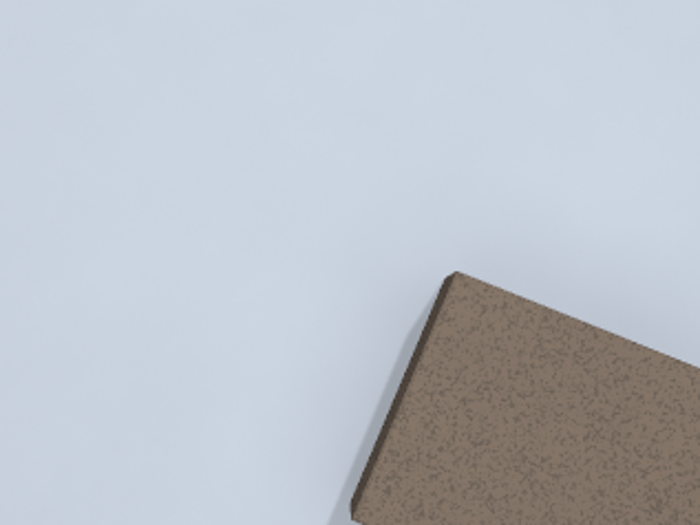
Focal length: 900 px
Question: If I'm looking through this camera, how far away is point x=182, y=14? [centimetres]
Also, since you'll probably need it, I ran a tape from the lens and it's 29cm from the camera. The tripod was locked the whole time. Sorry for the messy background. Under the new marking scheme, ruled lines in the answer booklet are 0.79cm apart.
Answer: 29cm from the camera.

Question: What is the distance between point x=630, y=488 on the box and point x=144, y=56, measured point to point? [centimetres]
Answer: Straight line: 19.4cm.

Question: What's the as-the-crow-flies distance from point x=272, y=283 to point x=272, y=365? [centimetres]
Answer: I get 2.6cm.

